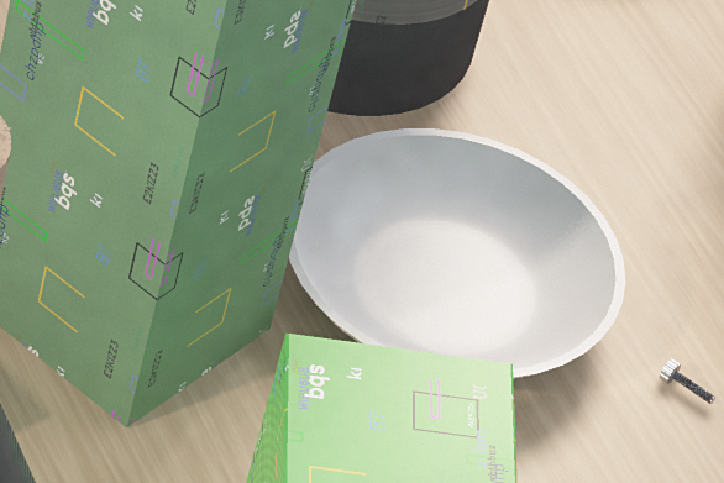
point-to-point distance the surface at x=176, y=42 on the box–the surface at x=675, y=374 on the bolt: 22.9 cm
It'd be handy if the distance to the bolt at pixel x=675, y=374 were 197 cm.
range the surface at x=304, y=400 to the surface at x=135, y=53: 10.5 cm
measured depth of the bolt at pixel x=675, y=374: 128.4 cm
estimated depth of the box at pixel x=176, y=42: 113.5 cm
